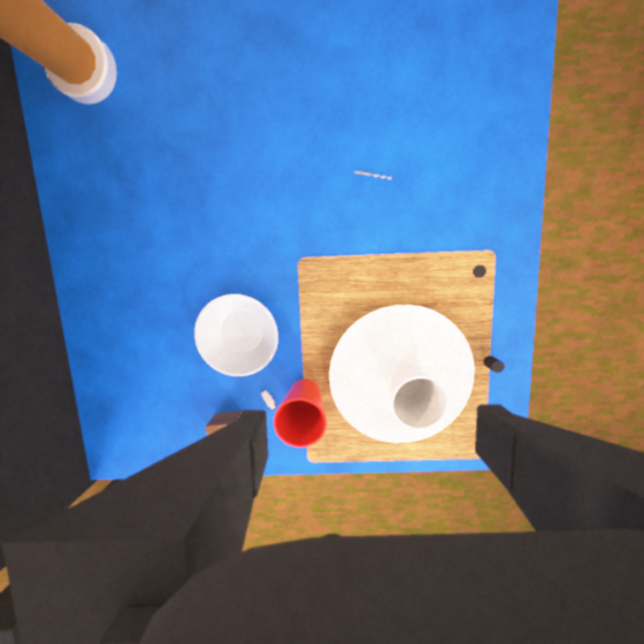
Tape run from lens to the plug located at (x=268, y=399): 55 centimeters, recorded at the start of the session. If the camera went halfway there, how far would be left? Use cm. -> 27.5 cm
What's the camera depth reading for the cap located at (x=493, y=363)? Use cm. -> approx. 50.6 cm
